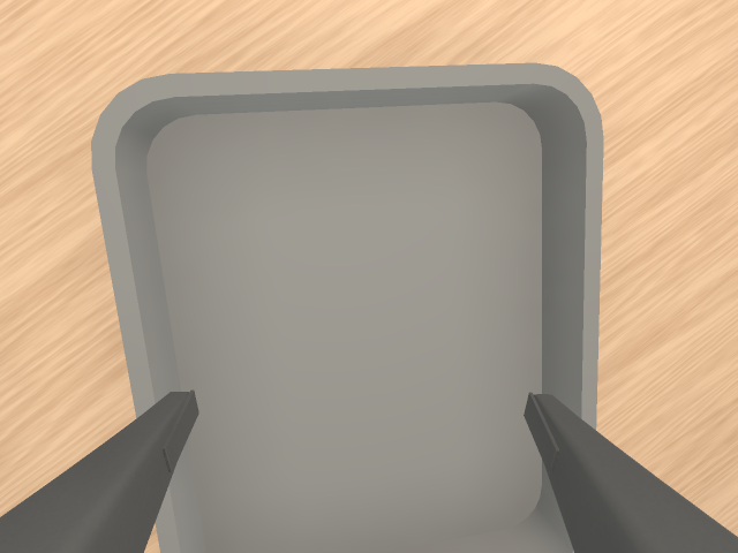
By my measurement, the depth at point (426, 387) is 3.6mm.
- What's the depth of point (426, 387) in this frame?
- Roughly 185mm. The 3.6mm figure must have the wrong number or unit.
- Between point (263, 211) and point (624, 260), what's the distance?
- roughly 154mm
